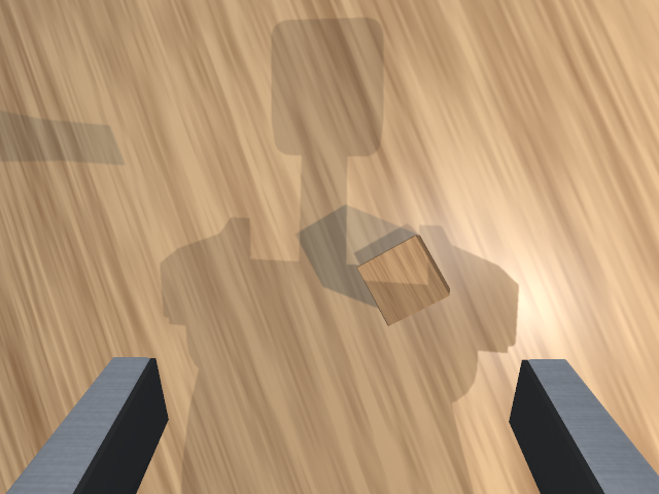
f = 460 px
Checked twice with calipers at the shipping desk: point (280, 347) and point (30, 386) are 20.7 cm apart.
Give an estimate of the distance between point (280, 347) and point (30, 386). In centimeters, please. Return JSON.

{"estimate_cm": 20.7}

